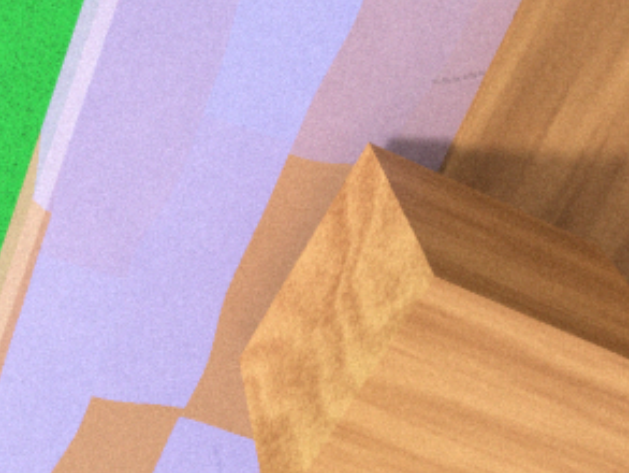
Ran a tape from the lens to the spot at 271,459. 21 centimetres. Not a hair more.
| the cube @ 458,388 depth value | 19 centimetres |
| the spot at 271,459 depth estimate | 21 centimetres |
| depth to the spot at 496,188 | 24 centimetres |
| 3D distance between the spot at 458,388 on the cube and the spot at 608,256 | 6 centimetres |
